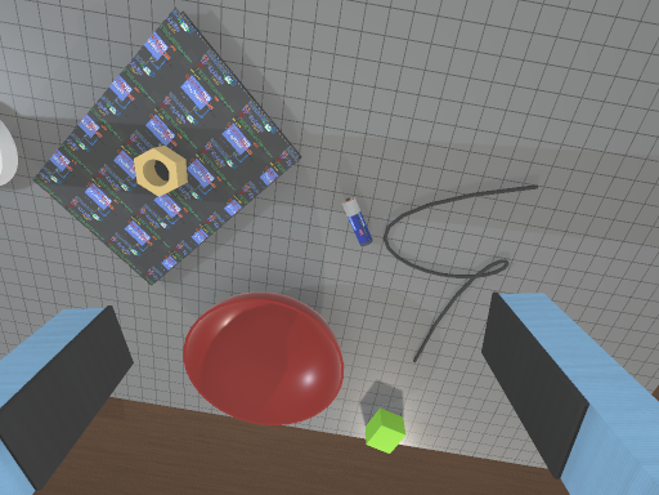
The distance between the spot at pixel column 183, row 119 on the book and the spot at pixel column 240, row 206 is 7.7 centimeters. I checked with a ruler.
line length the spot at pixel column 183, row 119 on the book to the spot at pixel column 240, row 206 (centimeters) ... 7.7
